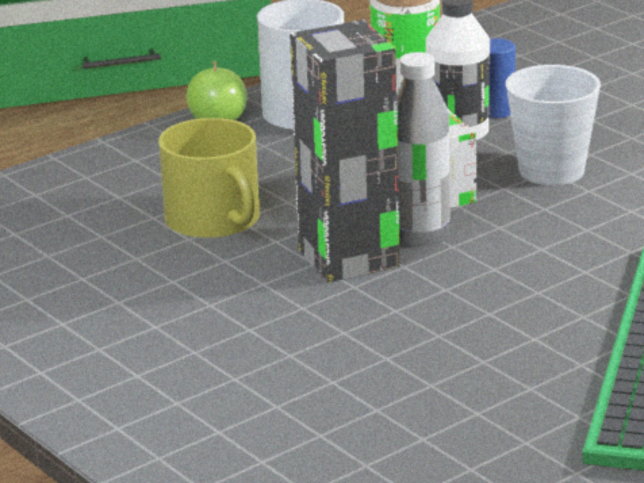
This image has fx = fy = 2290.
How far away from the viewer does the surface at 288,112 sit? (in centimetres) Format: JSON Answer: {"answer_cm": 230}
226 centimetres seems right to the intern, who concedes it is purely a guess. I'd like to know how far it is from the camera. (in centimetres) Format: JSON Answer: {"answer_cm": 230}
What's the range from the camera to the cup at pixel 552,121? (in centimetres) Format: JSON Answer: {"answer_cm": 213}
